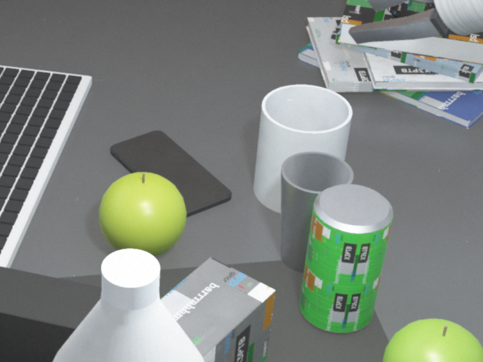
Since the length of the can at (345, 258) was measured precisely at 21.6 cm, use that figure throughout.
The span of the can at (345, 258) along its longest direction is 21.6 cm.
